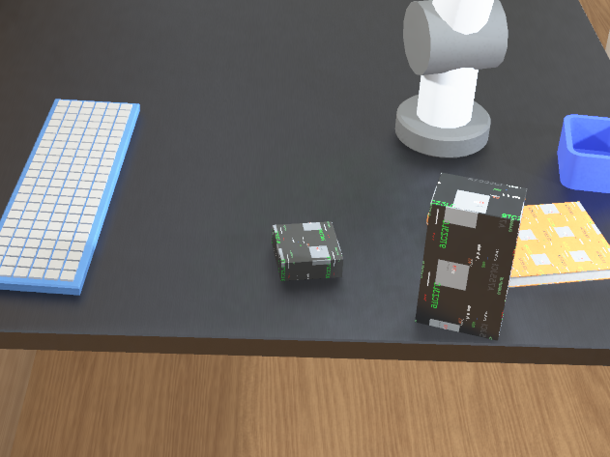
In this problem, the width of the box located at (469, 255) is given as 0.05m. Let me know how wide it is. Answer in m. 0.05m
